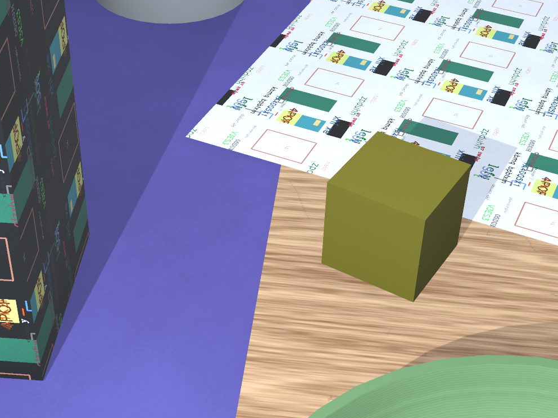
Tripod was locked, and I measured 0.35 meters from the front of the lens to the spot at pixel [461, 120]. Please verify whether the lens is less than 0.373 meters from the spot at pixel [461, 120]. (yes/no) Yes.
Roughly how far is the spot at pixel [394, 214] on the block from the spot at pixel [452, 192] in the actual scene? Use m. 0.019 meters
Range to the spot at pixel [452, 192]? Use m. The camera is 0.278 meters from the spot at pixel [452, 192].
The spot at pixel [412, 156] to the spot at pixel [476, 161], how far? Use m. I get 0.053 meters.
